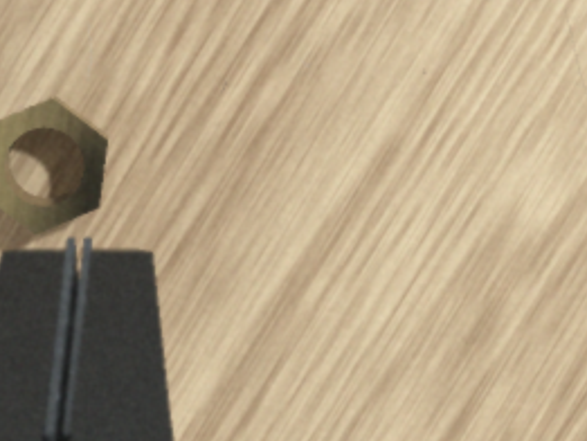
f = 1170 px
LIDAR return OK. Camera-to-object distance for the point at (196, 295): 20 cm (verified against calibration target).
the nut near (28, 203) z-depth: 18.3 cm
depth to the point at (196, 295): 20 cm
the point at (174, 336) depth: 20 cm
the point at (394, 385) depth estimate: 20.8 cm
